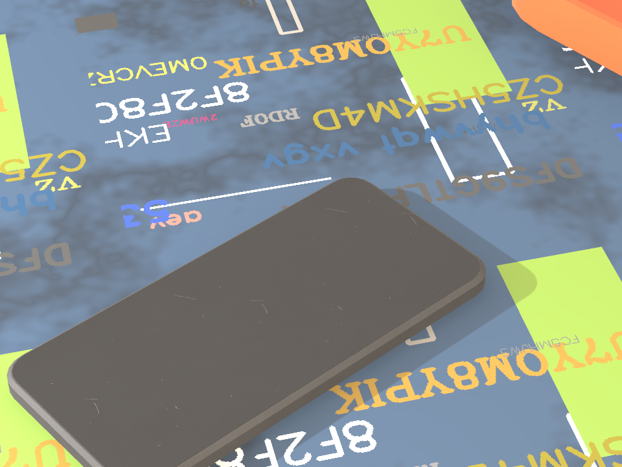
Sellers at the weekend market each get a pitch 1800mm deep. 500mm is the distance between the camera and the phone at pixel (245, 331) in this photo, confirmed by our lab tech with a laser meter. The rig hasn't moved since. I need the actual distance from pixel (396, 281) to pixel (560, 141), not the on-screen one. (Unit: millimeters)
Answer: 100
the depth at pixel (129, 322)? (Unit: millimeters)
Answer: 504
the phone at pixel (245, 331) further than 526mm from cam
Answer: nope
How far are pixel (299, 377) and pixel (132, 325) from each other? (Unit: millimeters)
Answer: 55
